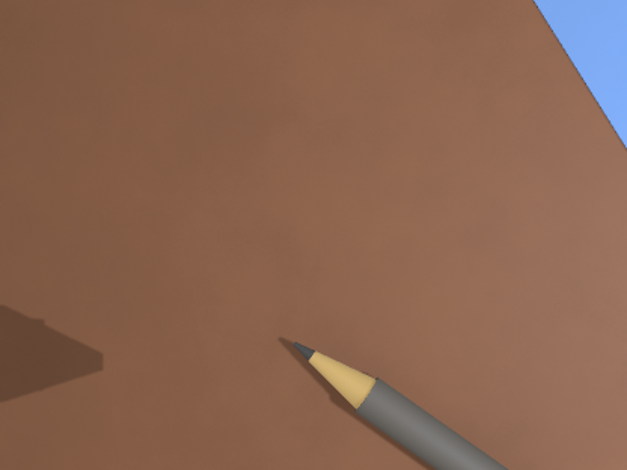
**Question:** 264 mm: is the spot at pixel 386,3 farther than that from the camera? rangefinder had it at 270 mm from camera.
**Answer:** yes

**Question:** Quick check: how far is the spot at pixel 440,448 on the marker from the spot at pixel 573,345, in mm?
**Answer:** 78 mm

